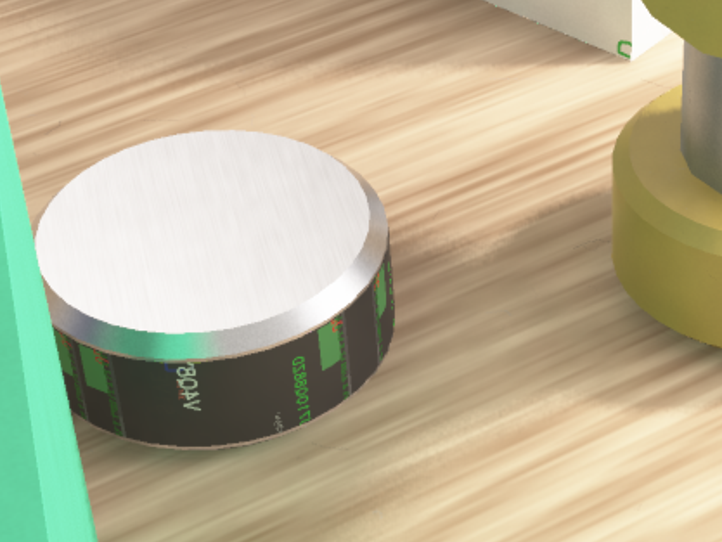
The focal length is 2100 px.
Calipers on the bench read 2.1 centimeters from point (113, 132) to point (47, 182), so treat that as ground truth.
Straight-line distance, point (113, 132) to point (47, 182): 2.1 centimeters.
